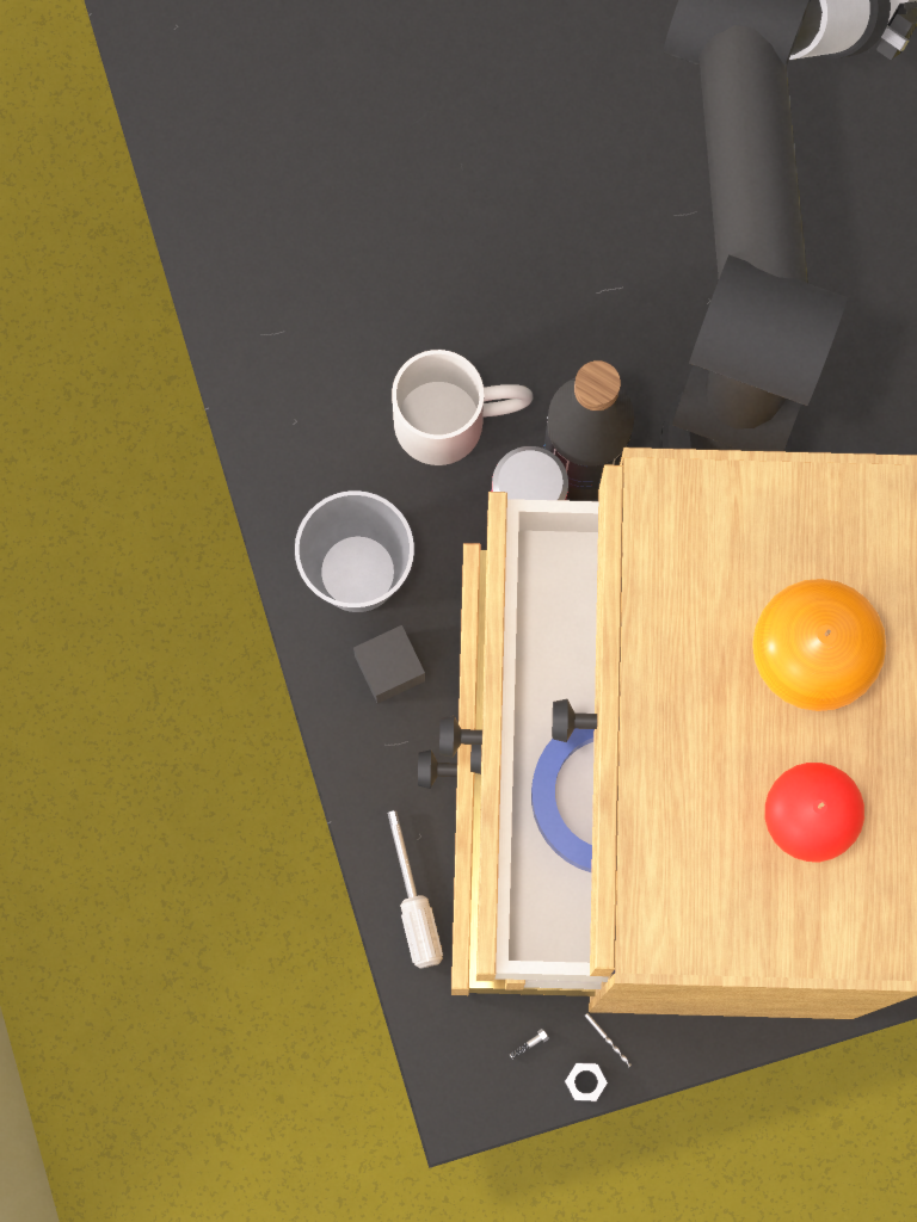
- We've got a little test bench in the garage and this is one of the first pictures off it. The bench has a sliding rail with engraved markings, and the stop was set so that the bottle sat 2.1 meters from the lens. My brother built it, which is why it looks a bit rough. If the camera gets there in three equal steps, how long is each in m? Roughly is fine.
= 0.7
